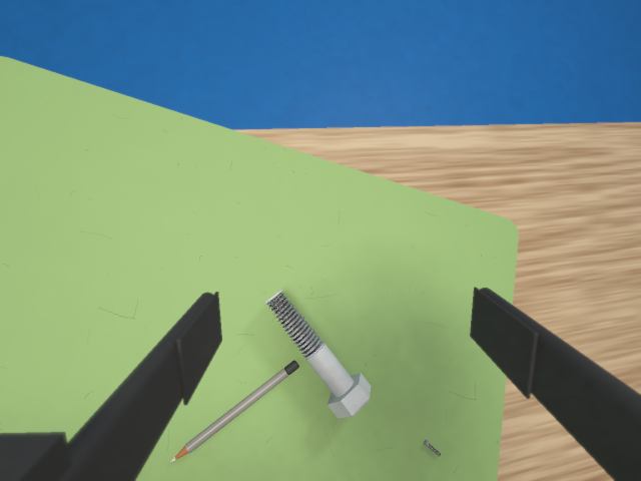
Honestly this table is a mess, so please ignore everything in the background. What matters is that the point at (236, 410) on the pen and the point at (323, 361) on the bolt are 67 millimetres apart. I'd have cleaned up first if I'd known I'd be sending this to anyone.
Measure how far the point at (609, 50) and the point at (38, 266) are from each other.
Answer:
around 2117 millimetres
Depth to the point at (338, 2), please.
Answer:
around 1268 millimetres
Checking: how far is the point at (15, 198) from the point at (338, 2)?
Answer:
around 1362 millimetres
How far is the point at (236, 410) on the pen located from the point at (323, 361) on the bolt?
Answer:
67 millimetres
